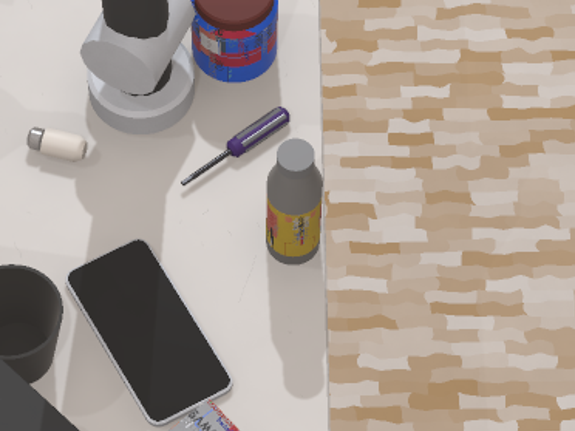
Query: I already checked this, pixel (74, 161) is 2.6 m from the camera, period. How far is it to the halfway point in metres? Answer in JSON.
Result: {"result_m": 1.3}
